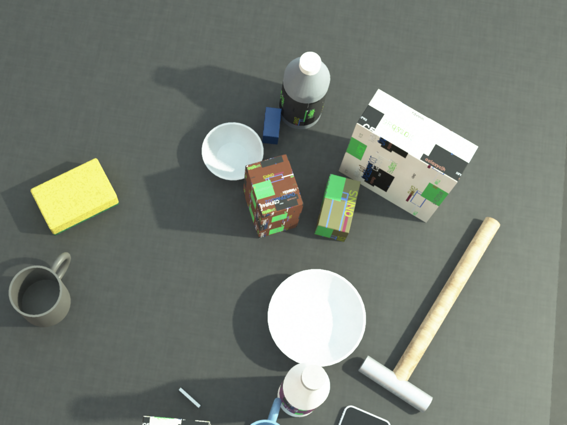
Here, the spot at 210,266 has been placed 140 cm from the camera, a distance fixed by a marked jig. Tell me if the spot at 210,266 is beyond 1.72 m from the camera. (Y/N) N
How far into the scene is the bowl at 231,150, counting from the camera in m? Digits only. 1.45
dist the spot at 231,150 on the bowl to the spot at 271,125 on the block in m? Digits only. 0.07
